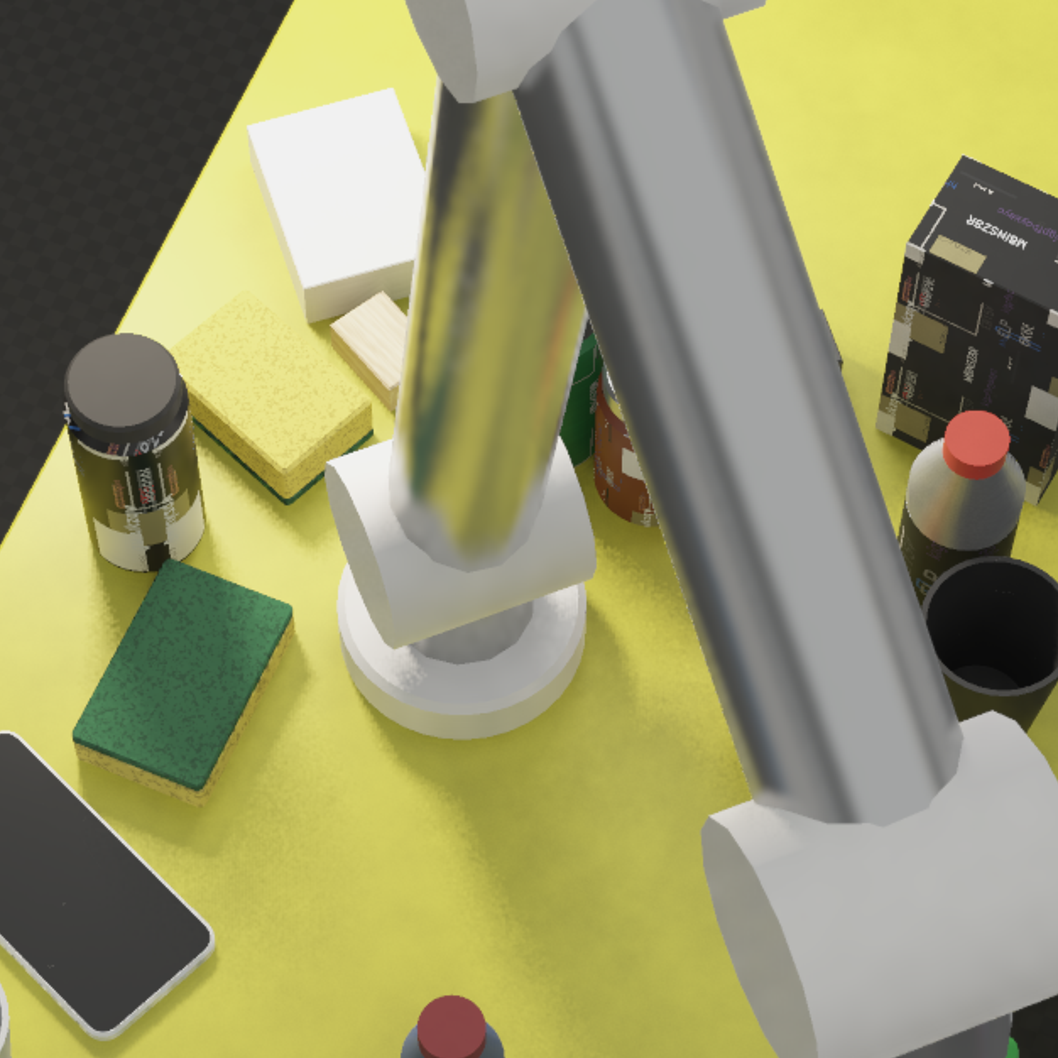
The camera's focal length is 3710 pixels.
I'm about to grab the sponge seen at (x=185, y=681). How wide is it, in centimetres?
Approximately 8 cm
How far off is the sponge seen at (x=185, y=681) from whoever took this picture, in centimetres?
Approximately 181 cm
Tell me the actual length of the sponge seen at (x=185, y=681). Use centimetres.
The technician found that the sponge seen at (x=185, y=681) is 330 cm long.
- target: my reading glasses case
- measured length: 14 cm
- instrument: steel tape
Roughly 11 cm. The 330 cm figure must have the wrong number or unit.
